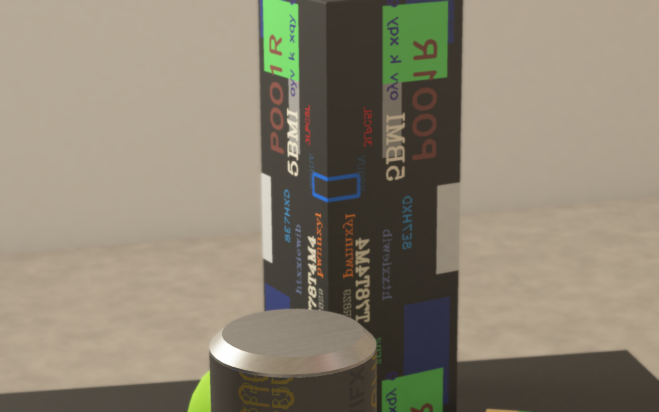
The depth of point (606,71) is 3.67 m.
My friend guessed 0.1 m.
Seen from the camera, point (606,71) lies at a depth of 3.67 m.
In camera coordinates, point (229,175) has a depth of 3.45 m.
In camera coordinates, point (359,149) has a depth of 0.67 m.
